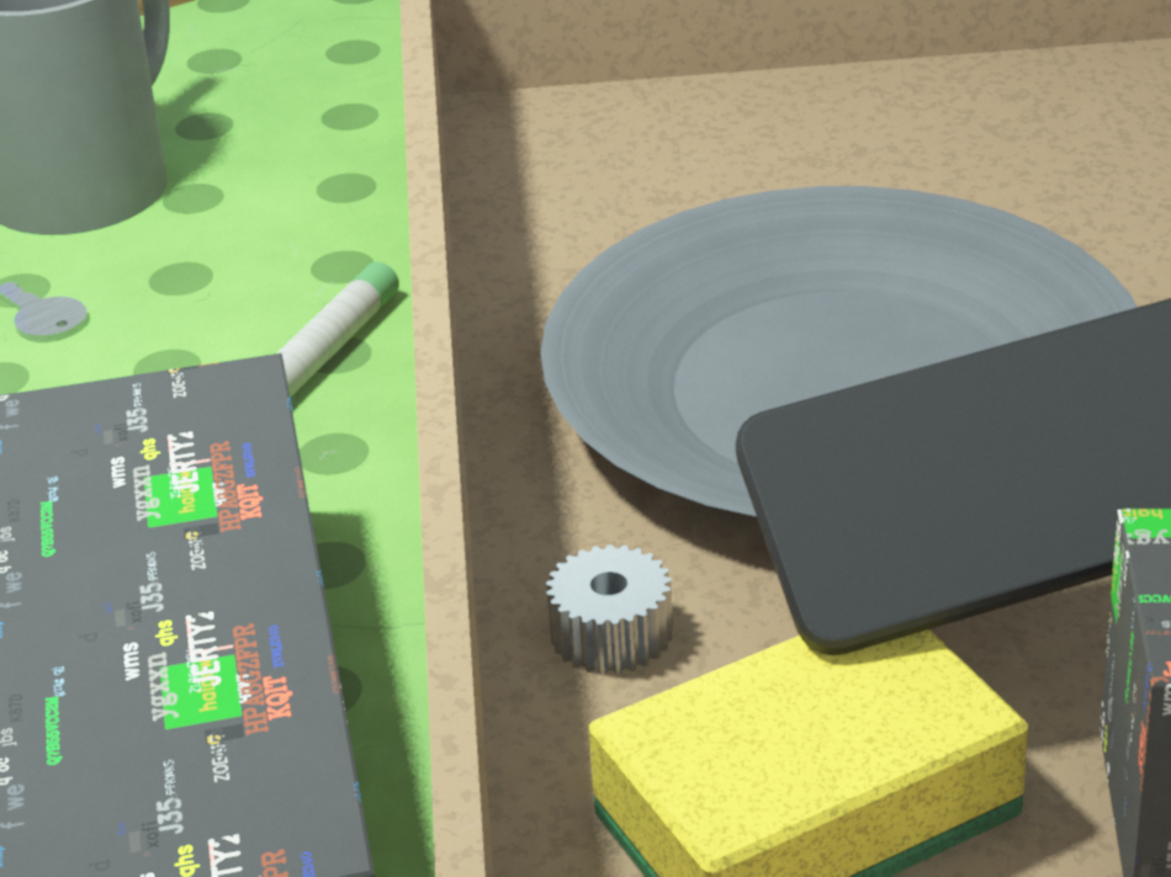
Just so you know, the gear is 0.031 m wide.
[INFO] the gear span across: 0.031 m
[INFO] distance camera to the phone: 0.605 m
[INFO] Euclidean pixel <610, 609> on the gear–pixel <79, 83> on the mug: 0.291 m
